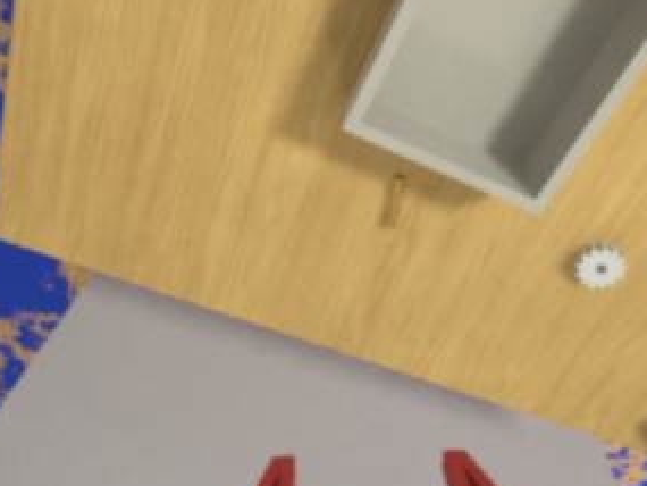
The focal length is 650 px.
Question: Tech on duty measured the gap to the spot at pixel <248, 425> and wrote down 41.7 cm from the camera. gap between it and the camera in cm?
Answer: The distance between the lens and the spot at pixel <248, 425> is 41.7 cm.

